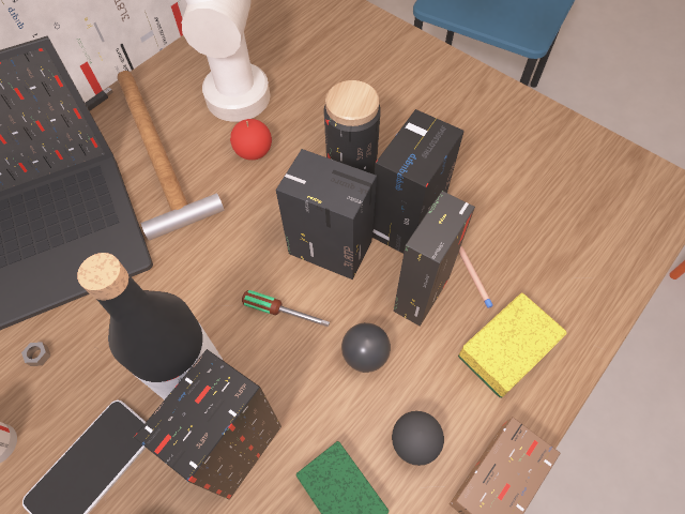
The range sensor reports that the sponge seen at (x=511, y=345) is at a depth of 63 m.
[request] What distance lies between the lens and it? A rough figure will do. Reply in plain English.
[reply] 63 m can't be right. It looks like about 63 centimeters.
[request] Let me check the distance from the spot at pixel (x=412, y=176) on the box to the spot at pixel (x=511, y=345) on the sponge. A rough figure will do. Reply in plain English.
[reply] The distance is about 23 centimeters.
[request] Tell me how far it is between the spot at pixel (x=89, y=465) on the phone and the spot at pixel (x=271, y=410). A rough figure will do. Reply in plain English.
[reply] approx 23 centimeters
